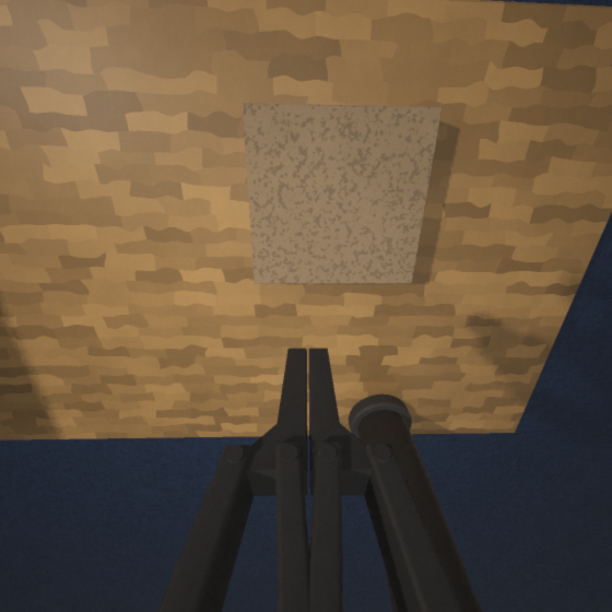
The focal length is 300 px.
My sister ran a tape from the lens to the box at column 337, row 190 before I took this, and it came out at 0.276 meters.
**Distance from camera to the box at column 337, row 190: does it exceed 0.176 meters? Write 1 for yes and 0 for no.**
1

